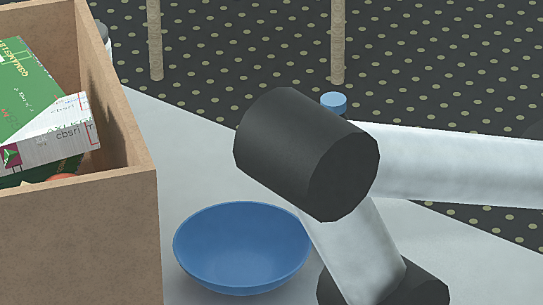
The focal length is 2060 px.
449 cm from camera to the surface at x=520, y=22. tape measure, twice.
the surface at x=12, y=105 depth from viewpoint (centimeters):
231
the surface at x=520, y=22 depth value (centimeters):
449
